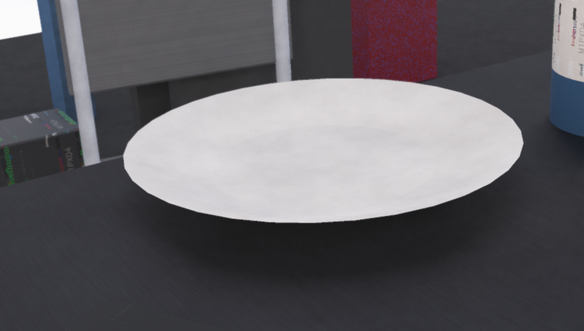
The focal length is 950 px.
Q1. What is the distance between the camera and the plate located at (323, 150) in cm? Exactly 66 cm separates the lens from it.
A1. 66 cm

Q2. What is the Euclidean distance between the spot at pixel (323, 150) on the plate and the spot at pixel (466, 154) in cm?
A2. 10 cm

